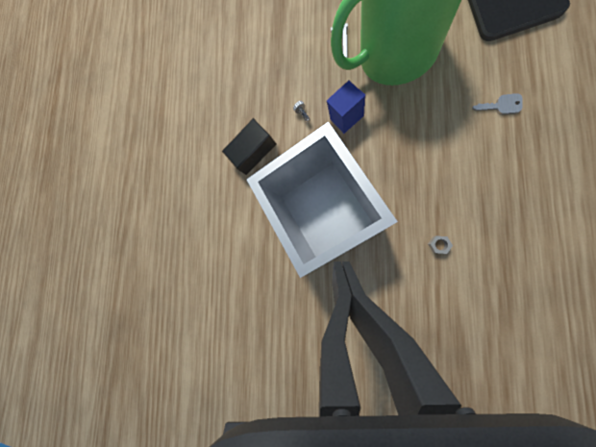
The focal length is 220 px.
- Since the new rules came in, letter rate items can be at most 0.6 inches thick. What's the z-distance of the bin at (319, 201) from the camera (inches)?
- It's roughly 9.7 inches from the lens.
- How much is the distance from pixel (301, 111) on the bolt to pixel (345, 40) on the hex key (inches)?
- Roughly 3.8 inches.
